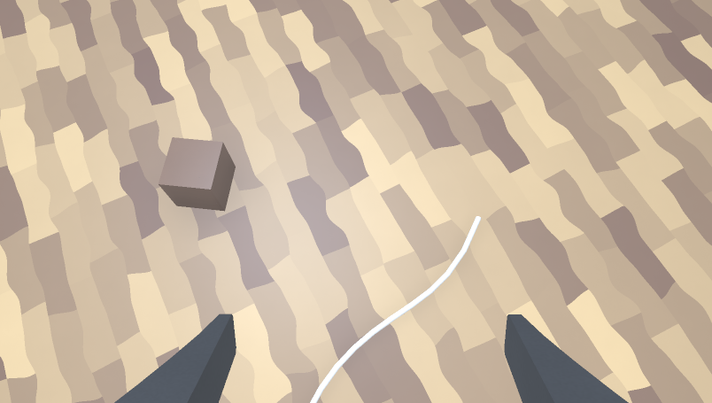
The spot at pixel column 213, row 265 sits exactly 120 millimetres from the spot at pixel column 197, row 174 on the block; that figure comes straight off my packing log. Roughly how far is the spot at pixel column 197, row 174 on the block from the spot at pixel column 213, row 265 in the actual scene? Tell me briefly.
120 millimetres, as you mentioned.
